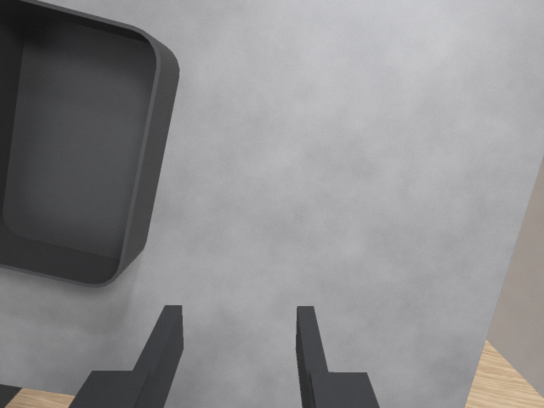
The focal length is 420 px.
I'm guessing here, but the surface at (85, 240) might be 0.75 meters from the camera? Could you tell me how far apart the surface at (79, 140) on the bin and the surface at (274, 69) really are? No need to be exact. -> 0.15 meters
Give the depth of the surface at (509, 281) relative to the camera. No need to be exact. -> 0.61 meters
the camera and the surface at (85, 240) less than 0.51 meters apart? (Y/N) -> Y
